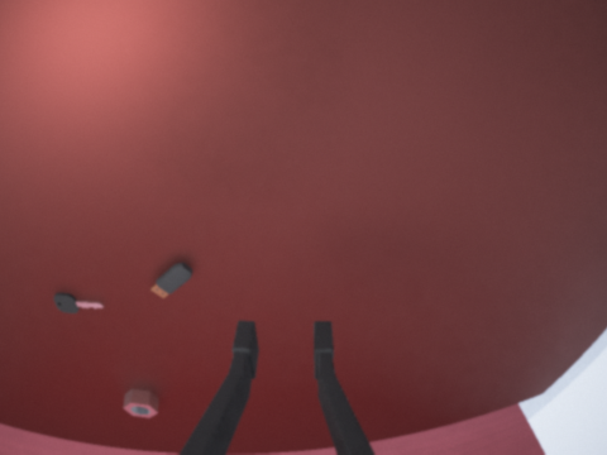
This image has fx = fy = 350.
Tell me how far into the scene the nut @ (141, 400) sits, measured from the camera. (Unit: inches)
13.7
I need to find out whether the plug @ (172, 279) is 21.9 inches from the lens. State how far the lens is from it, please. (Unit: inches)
10.1
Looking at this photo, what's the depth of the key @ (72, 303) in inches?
10.3
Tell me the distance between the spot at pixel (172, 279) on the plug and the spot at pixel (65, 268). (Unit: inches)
3.9
